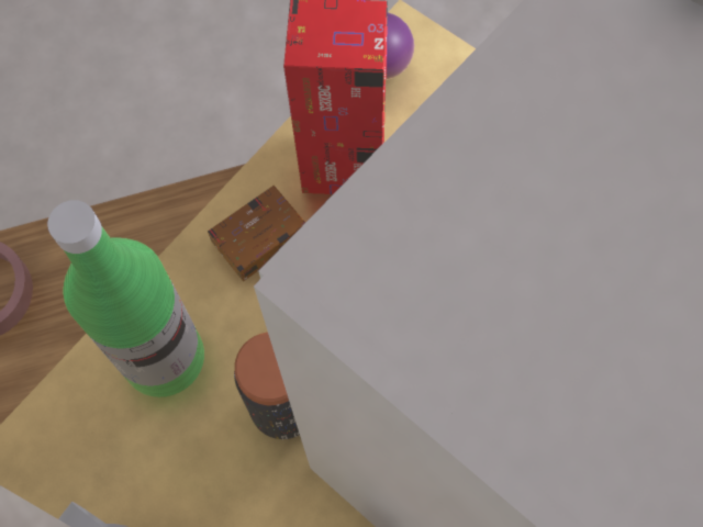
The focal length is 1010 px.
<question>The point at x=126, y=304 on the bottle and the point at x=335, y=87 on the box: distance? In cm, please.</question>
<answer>about 23.6 centimeters</answer>
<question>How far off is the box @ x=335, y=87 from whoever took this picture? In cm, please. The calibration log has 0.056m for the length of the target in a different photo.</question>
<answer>about 79.2 centimeters</answer>
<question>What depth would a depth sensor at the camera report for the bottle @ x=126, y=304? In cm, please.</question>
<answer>about 71.5 centimeters</answer>
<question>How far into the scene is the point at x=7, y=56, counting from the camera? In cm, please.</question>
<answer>about 199.8 centimeters</answer>
